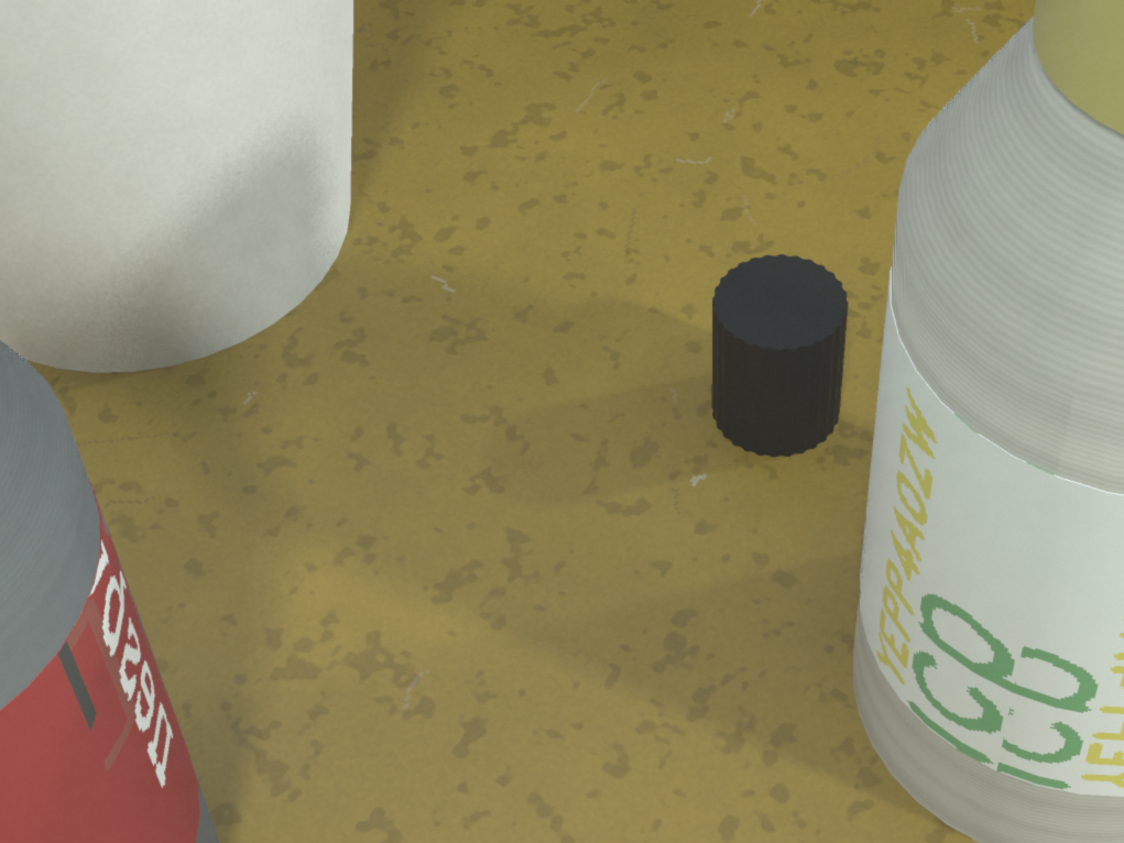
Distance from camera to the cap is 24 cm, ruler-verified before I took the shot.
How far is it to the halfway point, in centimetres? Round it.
12 cm
